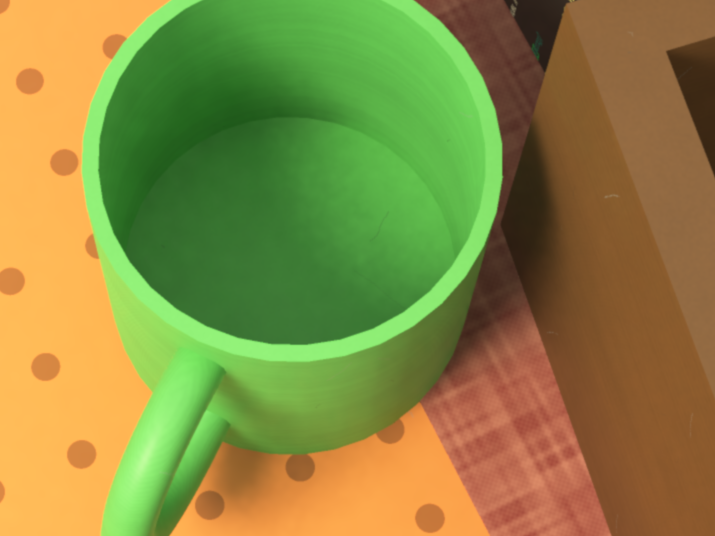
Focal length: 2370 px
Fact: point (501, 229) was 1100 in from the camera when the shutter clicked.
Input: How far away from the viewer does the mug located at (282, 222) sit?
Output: Approximately 19.7 in
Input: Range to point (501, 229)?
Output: Roughly 19.9 in. The 1100 in figure must have the wrong number or unit.
